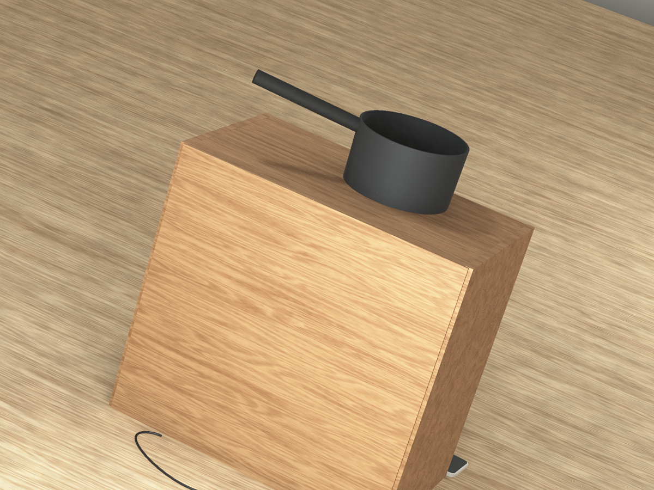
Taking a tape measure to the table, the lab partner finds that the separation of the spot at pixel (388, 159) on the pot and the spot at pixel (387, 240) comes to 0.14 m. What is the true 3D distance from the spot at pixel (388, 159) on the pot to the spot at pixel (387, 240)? 0.14 m
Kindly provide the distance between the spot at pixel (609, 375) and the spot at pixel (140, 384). 1.09 m
